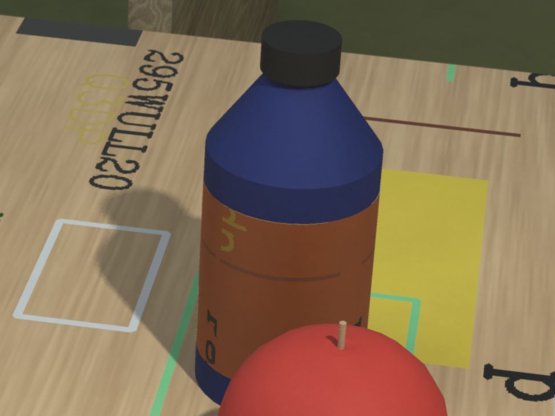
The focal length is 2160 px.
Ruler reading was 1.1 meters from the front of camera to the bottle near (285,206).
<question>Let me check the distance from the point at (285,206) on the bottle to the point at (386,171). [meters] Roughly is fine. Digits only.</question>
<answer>0.33</answer>
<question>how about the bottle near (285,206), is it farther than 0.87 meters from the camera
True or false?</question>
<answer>true</answer>
